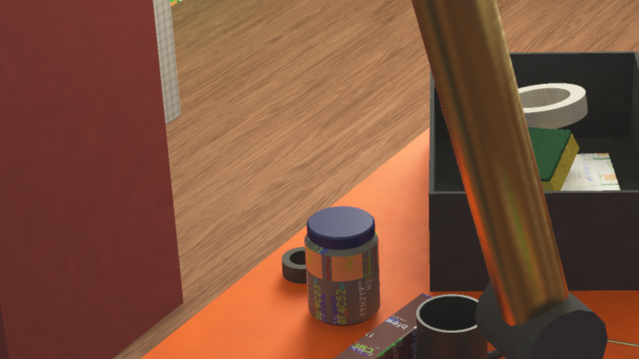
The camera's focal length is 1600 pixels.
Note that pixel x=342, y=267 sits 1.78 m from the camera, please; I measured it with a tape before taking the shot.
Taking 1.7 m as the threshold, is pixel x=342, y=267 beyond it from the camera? yes
